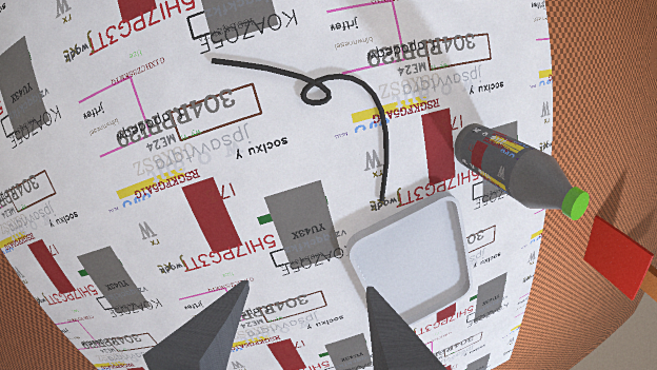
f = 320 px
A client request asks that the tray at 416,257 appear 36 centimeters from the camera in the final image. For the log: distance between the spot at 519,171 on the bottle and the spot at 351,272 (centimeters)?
27.4
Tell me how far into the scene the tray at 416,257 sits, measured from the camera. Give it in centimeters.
46.4
